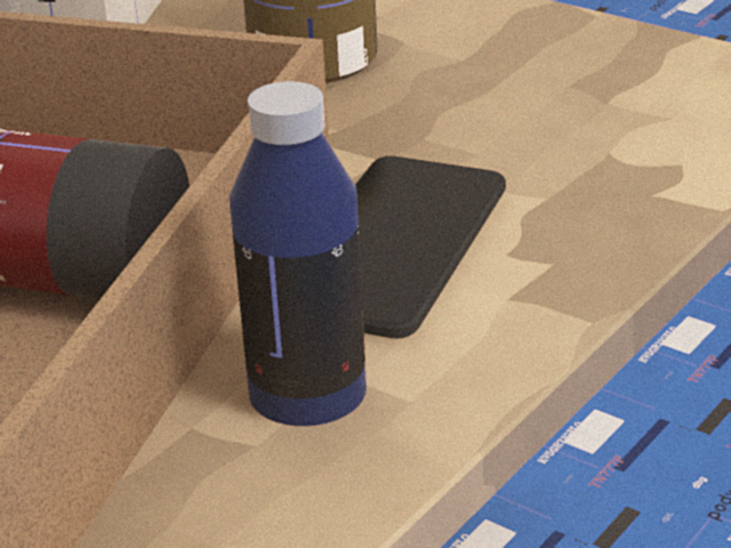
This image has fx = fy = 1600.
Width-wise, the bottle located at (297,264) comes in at 2 in.
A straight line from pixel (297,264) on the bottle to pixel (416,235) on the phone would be 6.7 in long.
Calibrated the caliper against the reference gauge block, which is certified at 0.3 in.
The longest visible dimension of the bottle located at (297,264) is 5.9 in.
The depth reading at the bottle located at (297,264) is 25.6 in.
